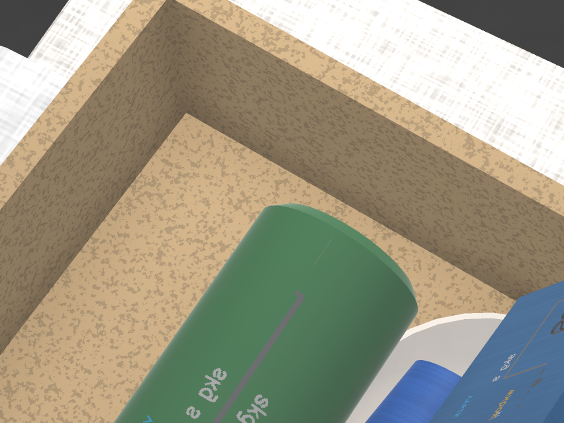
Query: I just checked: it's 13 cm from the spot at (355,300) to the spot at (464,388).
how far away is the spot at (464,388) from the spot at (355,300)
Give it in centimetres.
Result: 13 centimetres.
